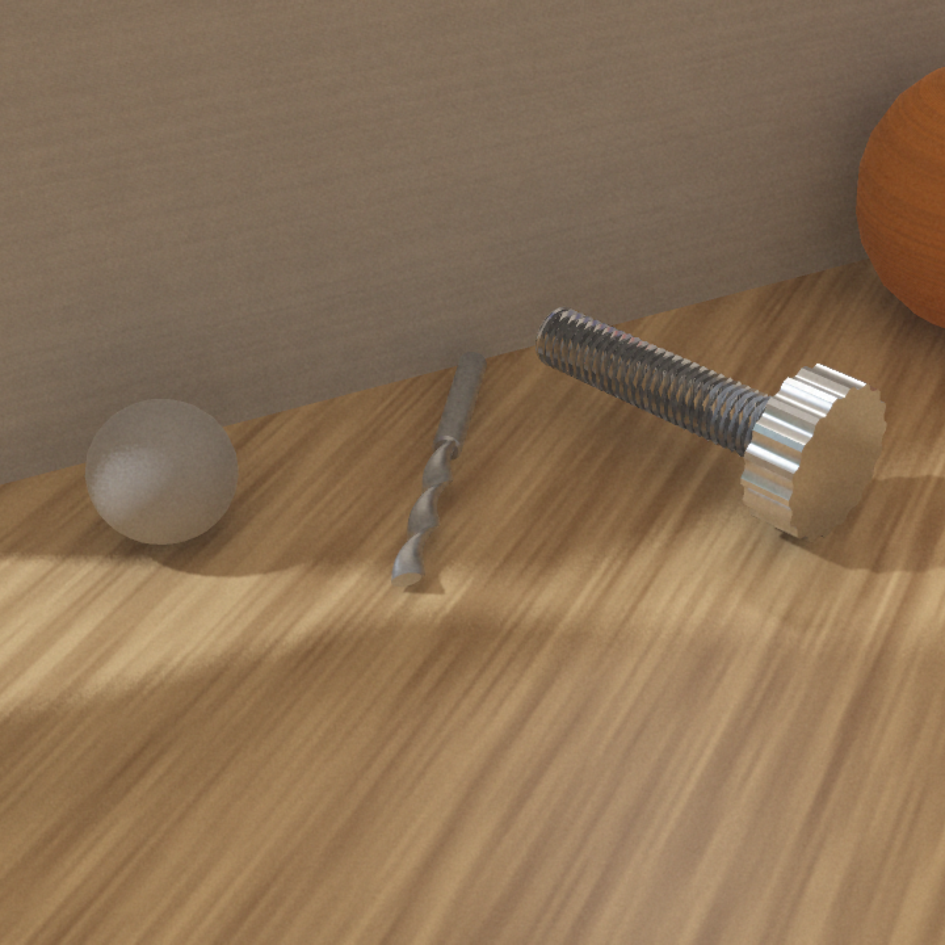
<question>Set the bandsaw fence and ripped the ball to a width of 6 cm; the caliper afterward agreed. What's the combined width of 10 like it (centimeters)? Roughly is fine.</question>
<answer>It works out to 60 cm.</answer>
